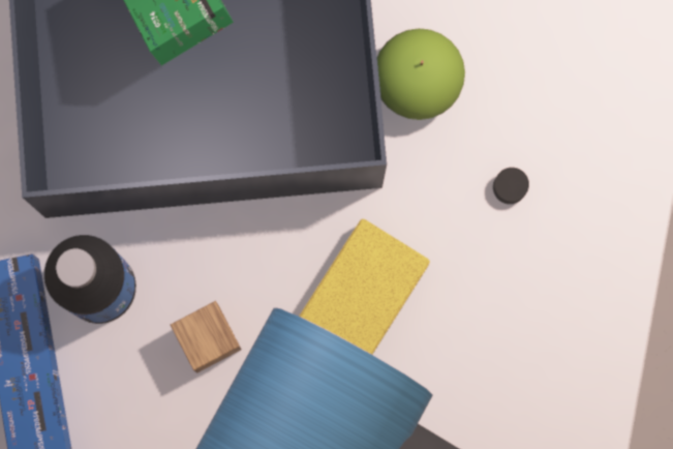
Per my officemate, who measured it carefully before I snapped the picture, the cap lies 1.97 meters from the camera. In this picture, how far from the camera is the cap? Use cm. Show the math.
Distance ~ 197.0 cm (from the question)
There's nothing to calculate: the depth is 197.0 cm.
